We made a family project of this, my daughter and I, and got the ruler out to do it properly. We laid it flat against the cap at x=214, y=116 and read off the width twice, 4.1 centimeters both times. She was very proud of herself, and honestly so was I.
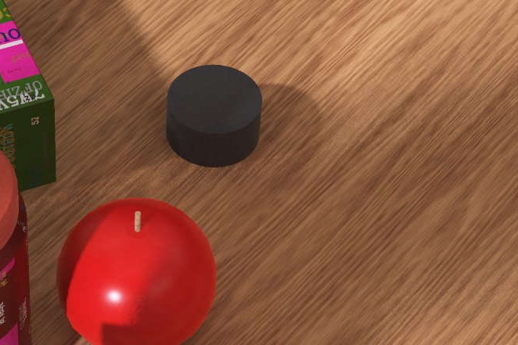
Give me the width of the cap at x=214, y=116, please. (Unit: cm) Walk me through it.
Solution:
True size ≈ 4.1 cm (from the question)
Answer: 4.1 cm
